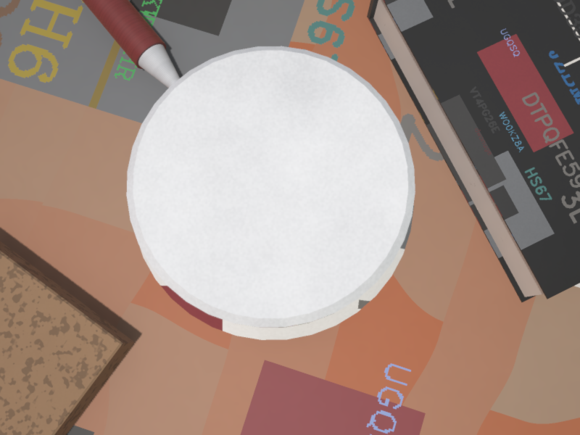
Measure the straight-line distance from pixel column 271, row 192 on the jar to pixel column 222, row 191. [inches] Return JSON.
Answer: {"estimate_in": 0.5}
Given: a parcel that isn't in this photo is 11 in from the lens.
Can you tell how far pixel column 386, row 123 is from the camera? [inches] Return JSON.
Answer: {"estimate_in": 6.2}
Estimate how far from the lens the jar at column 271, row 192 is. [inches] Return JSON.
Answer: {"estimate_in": 6.1}
